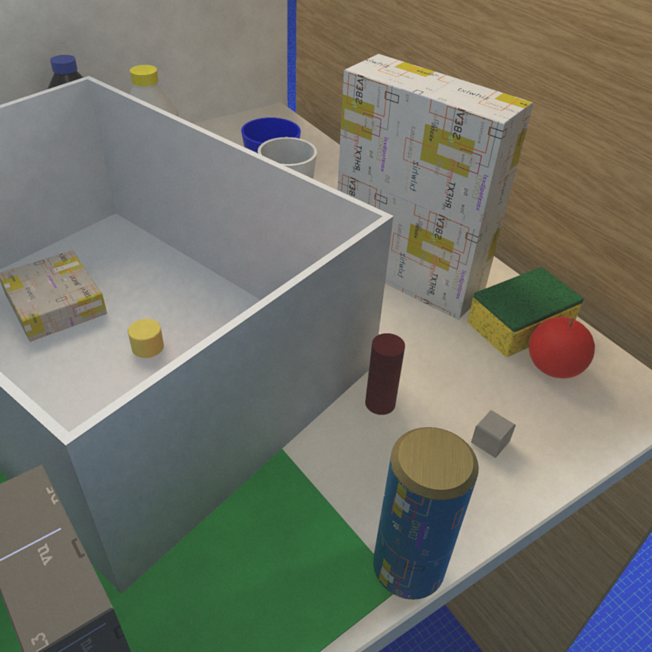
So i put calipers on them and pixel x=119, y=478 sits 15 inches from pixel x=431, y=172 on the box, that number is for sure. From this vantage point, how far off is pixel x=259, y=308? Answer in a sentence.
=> It's 16.6 inches away.
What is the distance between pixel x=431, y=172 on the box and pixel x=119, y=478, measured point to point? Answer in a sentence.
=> I get 15 inches.
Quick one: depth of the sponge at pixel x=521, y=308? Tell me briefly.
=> 24.7 inches.
